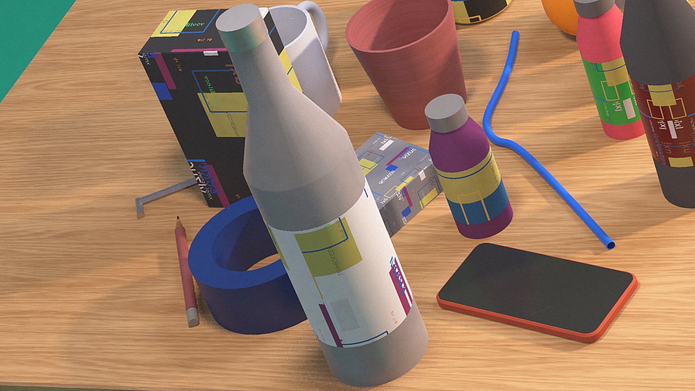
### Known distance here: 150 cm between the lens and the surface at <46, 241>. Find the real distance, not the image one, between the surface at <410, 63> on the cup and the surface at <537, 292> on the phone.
23 cm.

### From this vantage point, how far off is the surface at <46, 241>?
150 cm.

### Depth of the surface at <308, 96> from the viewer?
149 cm.

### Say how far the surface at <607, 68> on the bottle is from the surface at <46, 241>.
45 cm.

